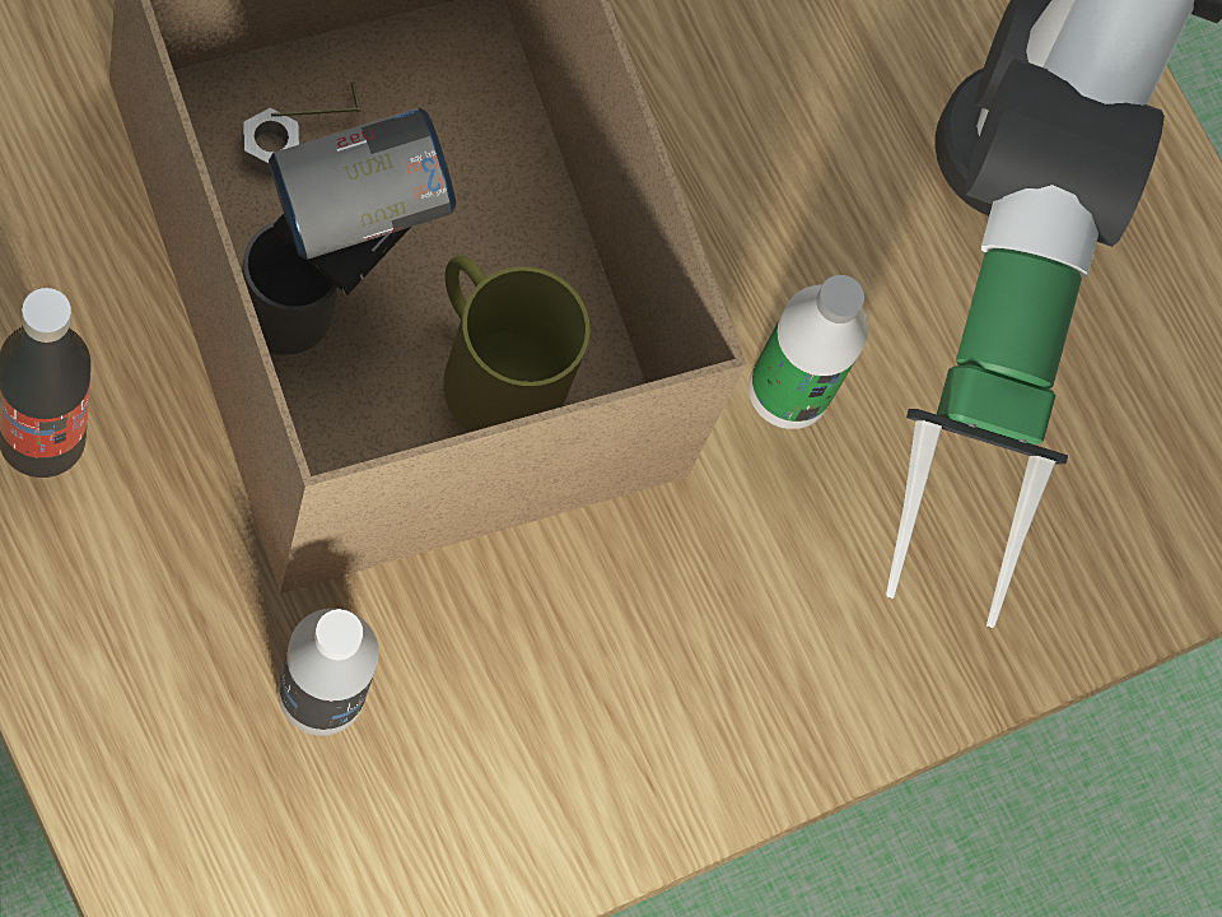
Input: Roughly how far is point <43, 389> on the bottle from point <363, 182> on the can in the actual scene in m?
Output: about 0.25 m
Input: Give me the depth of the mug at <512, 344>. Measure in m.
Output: about 2.61 m
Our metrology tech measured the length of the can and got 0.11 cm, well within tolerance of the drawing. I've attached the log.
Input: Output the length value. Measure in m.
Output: Roughly 0.11 m. The 0.11 cm figure must have the wrong number or unit.
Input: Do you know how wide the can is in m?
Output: about 0.07 m
